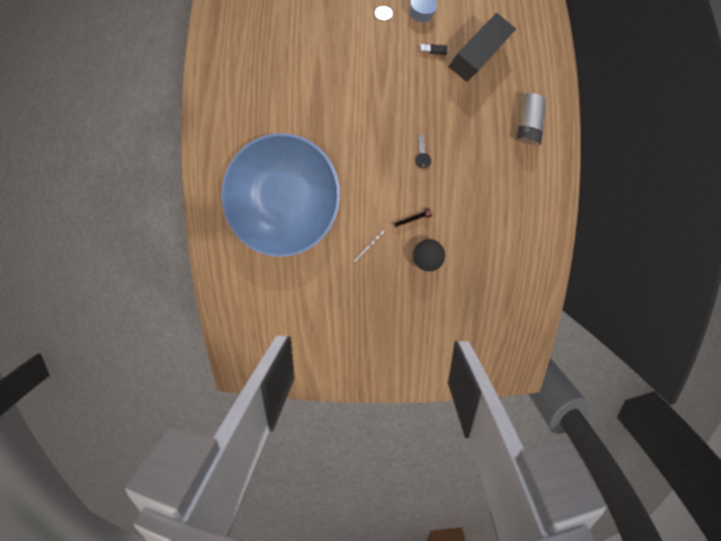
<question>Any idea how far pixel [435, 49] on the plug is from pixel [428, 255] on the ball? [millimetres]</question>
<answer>255</answer>
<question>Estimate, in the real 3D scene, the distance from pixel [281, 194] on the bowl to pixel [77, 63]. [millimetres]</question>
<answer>1984</answer>
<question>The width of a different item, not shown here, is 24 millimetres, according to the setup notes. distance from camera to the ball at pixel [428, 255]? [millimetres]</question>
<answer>352</answer>
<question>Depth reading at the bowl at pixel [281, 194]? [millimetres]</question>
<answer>372</answer>
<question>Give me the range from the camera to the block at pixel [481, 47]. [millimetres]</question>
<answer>271</answer>
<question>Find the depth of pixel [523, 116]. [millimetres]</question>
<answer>315</answer>
